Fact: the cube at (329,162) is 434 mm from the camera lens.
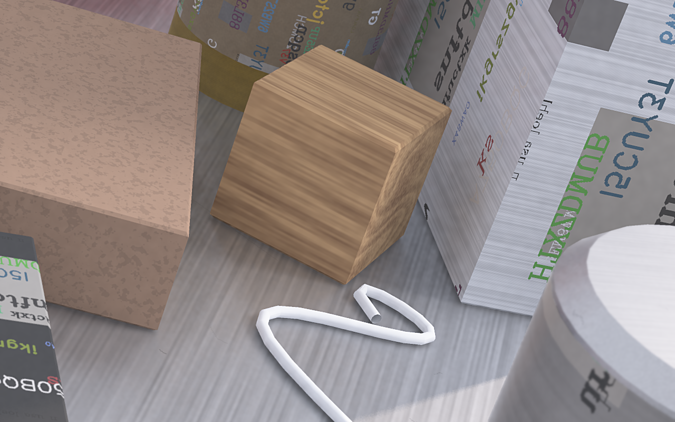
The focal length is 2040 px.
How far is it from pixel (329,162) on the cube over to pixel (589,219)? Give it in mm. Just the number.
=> 60
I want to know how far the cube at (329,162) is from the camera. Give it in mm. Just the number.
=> 434
